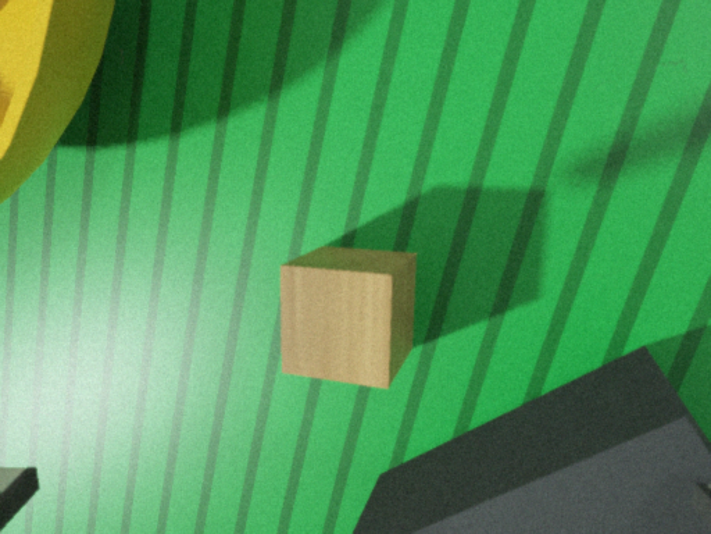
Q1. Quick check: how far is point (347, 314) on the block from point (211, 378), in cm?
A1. Approx. 6.7 cm

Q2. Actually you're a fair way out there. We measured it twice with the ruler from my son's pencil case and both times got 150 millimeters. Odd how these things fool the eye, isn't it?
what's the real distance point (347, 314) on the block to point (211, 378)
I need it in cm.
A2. 15 cm

